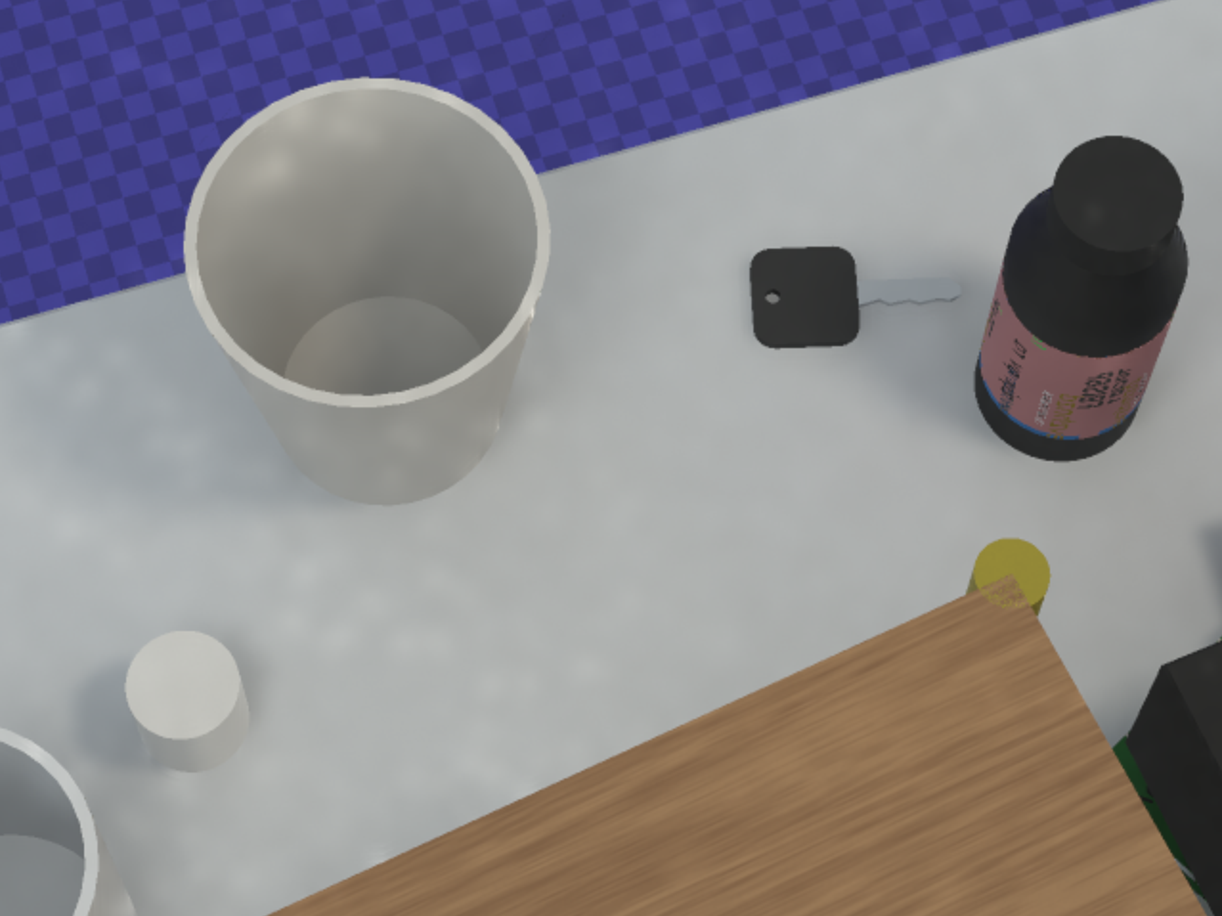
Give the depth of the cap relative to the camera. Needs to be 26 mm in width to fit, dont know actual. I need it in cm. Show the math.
True size ≈ 2.7 cm
Endpoints: (134, 719), (241, 683)
Size in pixels = √((241 − 134)² + (719 − 683)²) = 113 px
Focal length ≈ 3410 px
Distance = focal length × true size / size in pixels = 3410 × 2.7 / 113 = 81.5 cm
